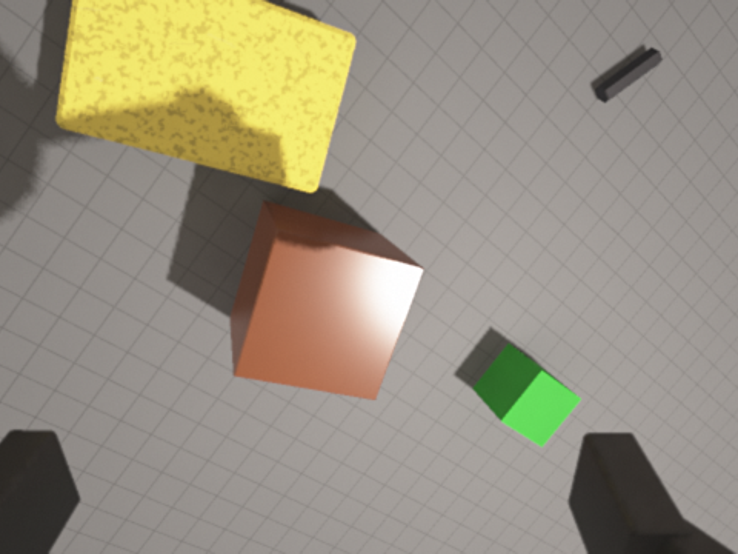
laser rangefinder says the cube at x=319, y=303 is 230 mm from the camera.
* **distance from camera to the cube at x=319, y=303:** 230 mm.
